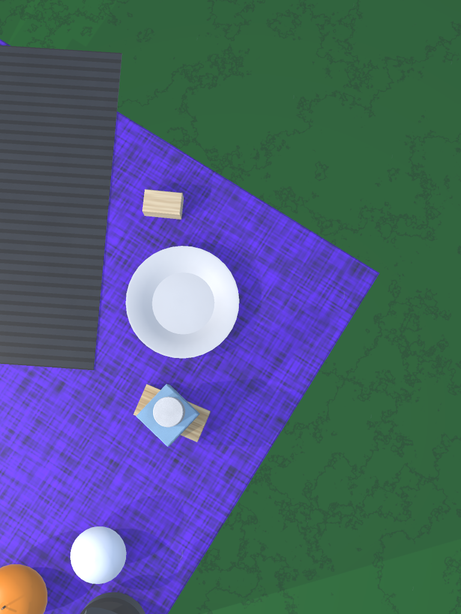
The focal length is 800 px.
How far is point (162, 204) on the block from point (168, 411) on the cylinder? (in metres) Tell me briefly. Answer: Approximately 0.278 meters.
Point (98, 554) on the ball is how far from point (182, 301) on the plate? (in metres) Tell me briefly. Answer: About 0.326 meters, straight-line.
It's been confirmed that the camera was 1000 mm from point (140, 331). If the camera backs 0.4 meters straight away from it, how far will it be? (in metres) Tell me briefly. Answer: It works out to 1.4 meters.
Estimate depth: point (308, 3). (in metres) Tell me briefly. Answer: 1.949 meters.
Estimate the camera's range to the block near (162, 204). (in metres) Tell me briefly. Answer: 1.01 meters from the camera.
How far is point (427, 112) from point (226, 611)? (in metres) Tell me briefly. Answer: I get 1.243 meters.
